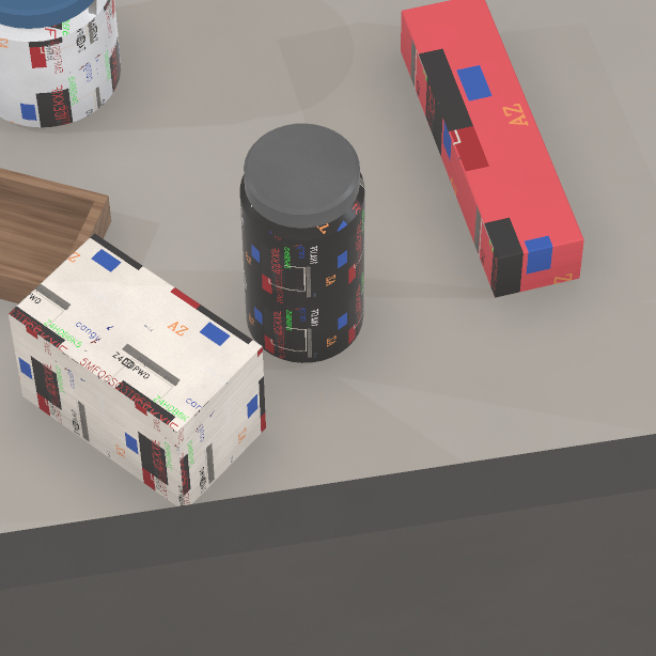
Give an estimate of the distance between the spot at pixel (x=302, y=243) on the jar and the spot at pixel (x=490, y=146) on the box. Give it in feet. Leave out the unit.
0.6
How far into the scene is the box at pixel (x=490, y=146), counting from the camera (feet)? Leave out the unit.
4.9
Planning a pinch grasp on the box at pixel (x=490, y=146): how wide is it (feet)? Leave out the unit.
0.2
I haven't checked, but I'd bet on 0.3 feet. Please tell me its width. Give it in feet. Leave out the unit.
0.2
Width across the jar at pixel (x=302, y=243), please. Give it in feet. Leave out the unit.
0.2
